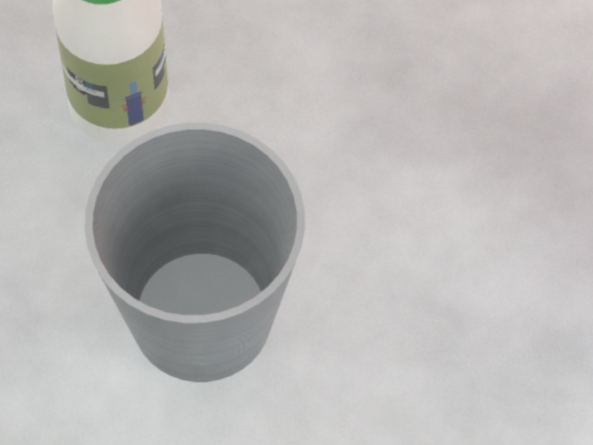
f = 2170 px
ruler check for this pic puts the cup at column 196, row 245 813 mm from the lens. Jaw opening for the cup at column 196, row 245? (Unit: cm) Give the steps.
Depth = 81.3 cm, as given
Edges: (87, 209), (286, 283)
Apparent size = sqrt((286 - 87)**2 + (283 - 209)**2) = 212 px
True size = depth * apparent size / focal length = 81.3 * 212 / 2170 = 7.9 cm
